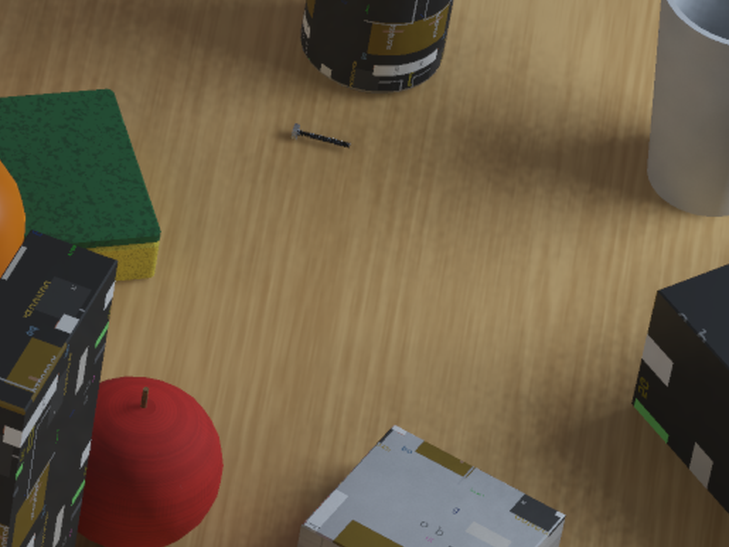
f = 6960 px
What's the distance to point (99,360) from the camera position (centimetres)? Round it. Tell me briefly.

282 cm from the camera.

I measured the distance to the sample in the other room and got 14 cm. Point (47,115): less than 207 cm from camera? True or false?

false

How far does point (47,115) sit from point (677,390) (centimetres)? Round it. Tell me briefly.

roughly 31 cm

